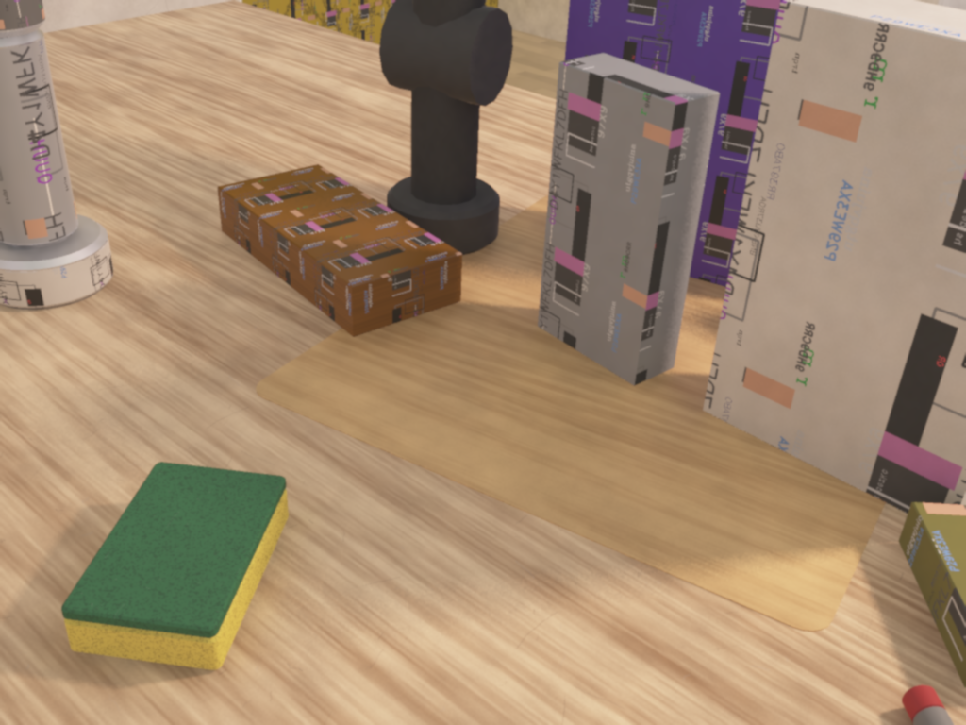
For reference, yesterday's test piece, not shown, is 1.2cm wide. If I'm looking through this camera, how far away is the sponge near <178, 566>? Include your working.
Actual size ~ 6.9 cm
Edges: (110, 533), (252, 596)
Size in pixels = sqrt((252 - 110)**2 + (596 - 533)**2) = 155 px
Focal length ~ 1020 px
Depth = focal length * actual size / size in pixels = 1020 * 6.9 / 155 = 45.4 cm
